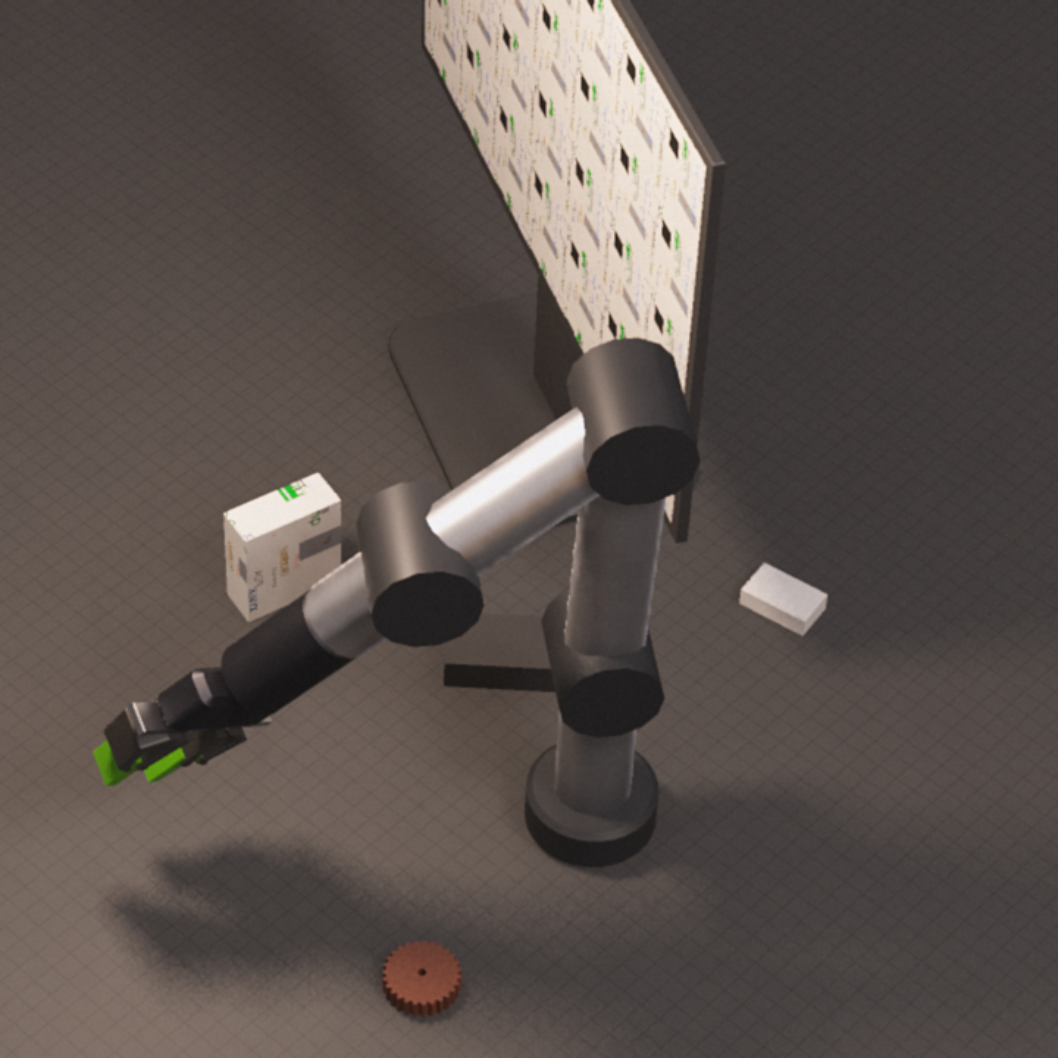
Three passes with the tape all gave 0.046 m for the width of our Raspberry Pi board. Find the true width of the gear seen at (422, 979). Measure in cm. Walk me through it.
Distance from the camera ≈ 209.7 cm
Edge pixels: (382, 979), (460, 979)
Span in pixels = 460 - 382 = 78 px
Focal length ≈ 3410 px
True span = distance from the camera · span in pixels / focal length = 209.7 · 78 / 3410 = 4.8 cm
